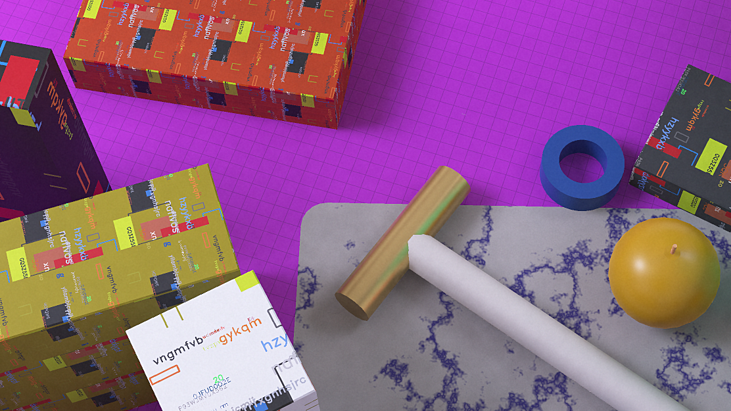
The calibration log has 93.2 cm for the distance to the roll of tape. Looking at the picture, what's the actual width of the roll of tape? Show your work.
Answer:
Distance ≈ 93.2 cm, as given
Edge pixels: (542, 160), (621, 175)
Apparent span = √((621 - 542)² + (175 - 160)²) = 80 px
Focal length ≈ 1420 px
Real span = distance · apparent span / focal length = 93.2 · 80 / 1420 = 5.3 cm
